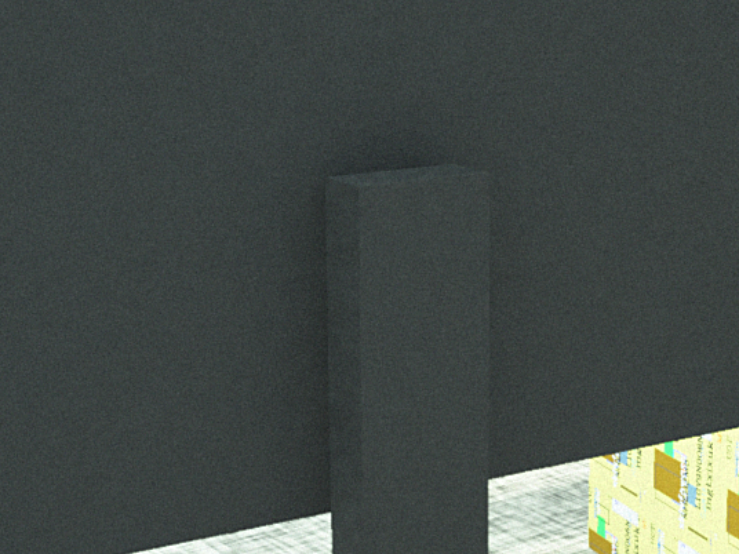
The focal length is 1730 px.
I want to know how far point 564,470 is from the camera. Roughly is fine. 116 centimeters
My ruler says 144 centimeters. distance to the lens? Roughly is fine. 144 centimeters
